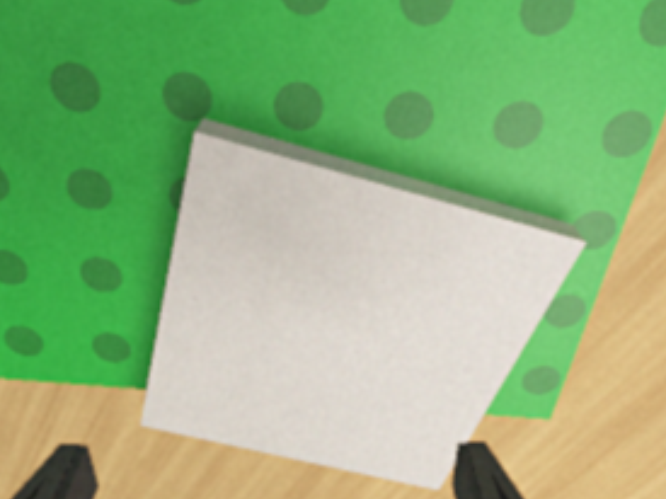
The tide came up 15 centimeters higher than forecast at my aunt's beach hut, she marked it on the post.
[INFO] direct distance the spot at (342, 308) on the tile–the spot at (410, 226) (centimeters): 3
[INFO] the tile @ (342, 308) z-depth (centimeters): 16.2
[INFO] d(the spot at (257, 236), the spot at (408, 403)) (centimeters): 6.9
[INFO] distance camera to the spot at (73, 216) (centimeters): 16
